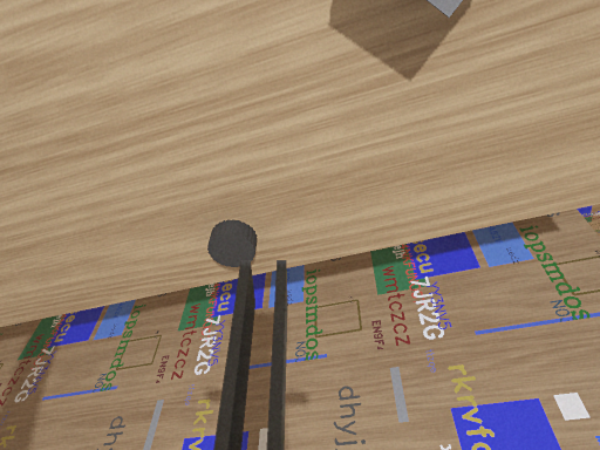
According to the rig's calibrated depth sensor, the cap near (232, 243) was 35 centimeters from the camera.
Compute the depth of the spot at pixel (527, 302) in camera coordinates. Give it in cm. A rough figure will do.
The camera is 50 centimeters from the spot at pixel (527, 302).

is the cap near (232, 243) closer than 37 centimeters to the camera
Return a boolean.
true

